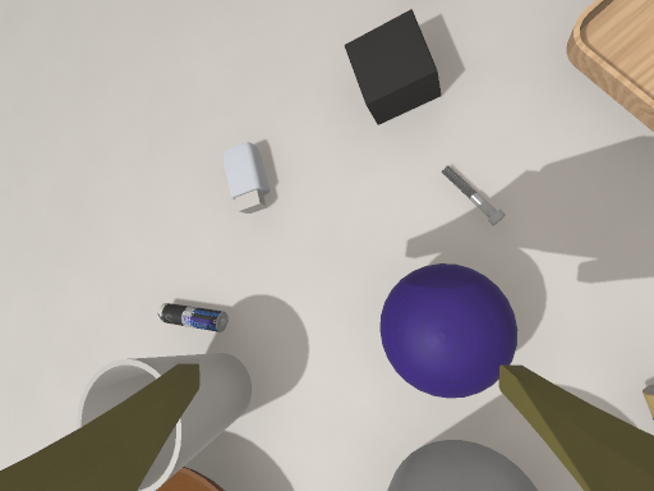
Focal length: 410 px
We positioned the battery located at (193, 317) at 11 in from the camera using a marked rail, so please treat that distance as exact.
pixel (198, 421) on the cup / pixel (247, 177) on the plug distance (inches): 5.9
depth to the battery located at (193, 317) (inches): 11
